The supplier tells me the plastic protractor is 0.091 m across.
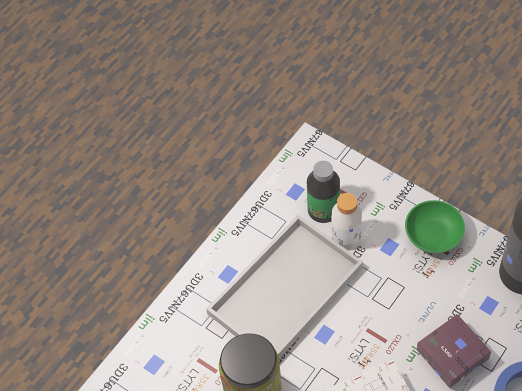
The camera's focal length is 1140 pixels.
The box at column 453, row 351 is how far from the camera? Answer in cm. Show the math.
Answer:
Real size: about 8.1 cm
Endpoints: (432, 368), (473, 333)
Apparent size = sqrt((473 - 432)^2 + (368 - 333)^2) = 54 px
Depth = focal length * real size / apparent size = 1140 * 8.1 / 54 = 171.0 cm
